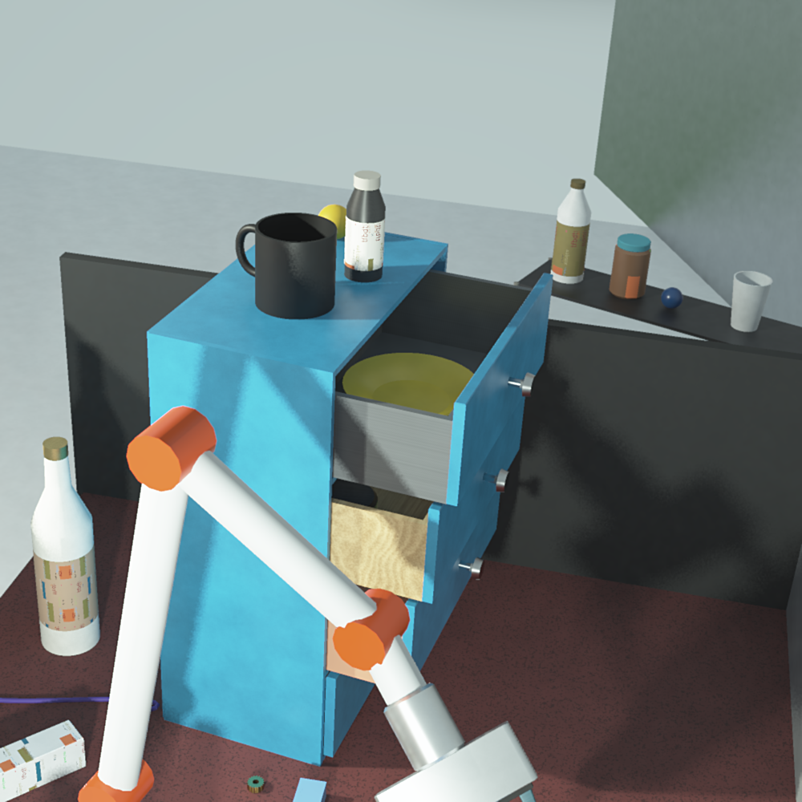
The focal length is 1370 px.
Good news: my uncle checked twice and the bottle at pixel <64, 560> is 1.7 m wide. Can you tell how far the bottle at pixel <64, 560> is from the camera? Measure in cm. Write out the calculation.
1.7 m can't be right, so I'll go by the picture.
Real span ~ 7.4 cm
Edges: (33, 548), (93, 543)
Apparent span = sqrt((93 - 33)**2 + (548 - 543)**2) = 60 px
Distance from the camera = focal length * real span / apparent span = 1370 * 7.4 / 60 = 169.0 cm
